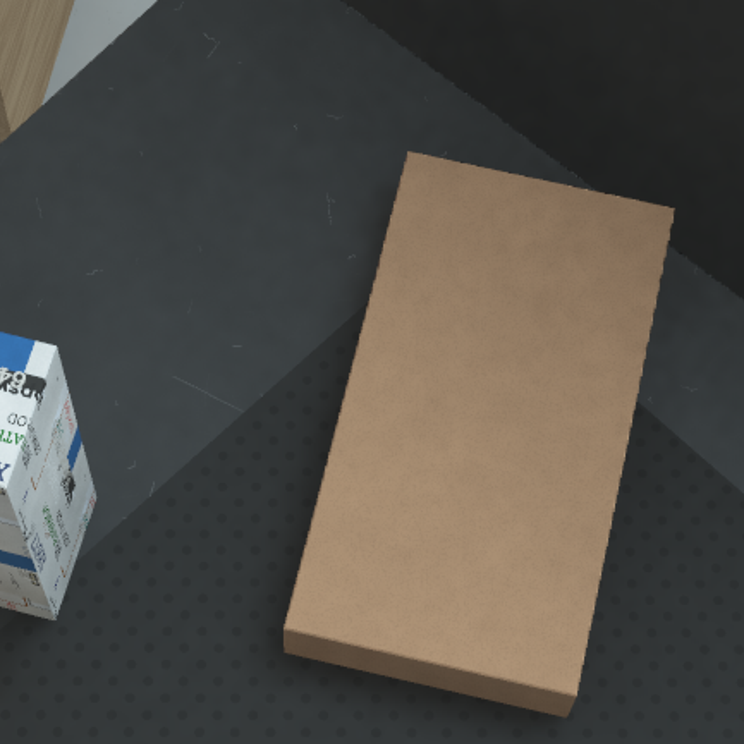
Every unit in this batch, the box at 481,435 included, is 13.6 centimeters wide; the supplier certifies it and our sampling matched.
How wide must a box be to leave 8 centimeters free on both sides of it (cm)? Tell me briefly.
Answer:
That comes to 29.6 centimeters.
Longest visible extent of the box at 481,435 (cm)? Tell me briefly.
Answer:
The longest visible dimension of the box at 481,435 is 26.3 centimeters.
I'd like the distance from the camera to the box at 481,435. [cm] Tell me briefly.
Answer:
The z-distance from the camera to the box at 481,435 is 94 centimeters.
